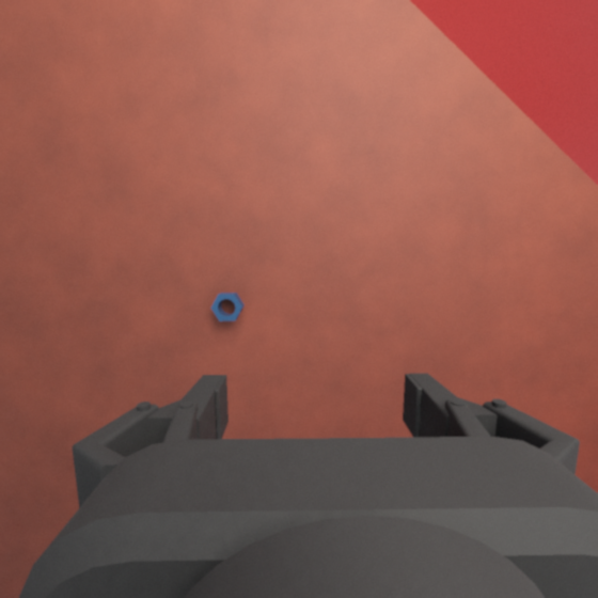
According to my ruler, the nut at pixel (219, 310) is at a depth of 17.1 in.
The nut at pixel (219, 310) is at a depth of 17.1 in.
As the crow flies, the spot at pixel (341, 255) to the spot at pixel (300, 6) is 12 in.
